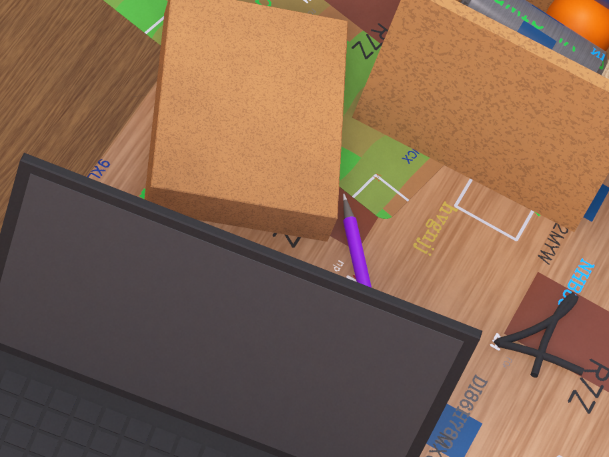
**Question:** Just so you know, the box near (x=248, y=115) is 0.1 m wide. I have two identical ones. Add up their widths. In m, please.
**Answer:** It works out to 0.2 m.

